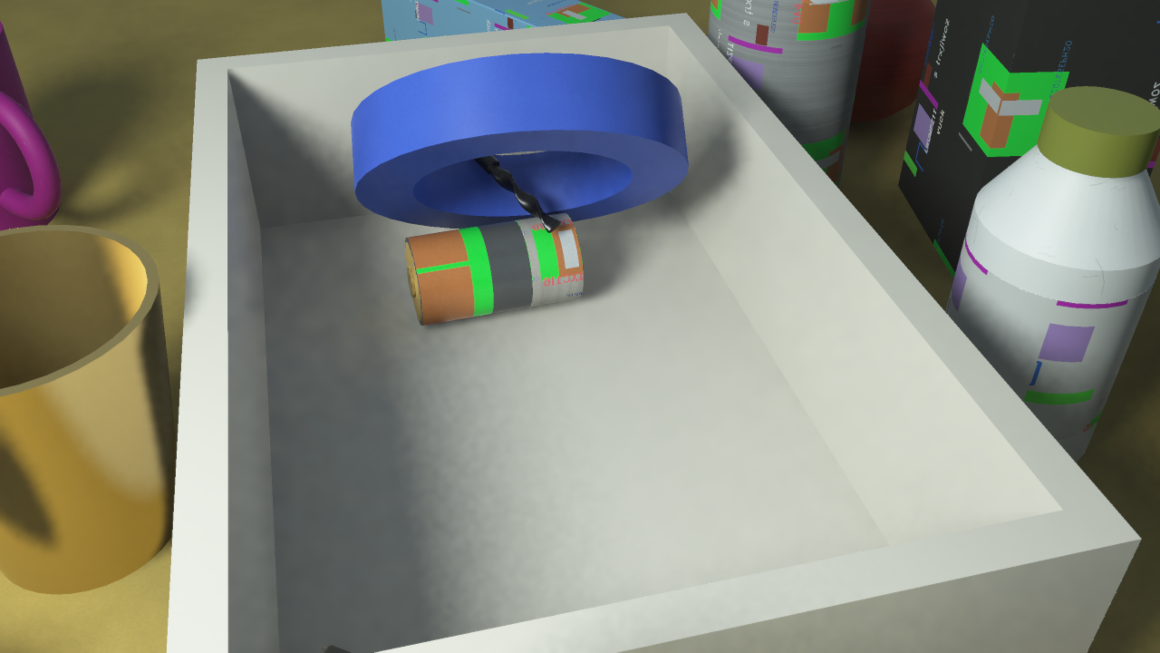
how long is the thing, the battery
6.3 centimetres
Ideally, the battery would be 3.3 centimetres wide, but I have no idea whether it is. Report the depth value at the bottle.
30.3 centimetres
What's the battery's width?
3.2 centimetres
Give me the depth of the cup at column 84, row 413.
27 centimetres
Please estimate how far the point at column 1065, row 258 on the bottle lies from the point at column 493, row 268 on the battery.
18.8 centimetres
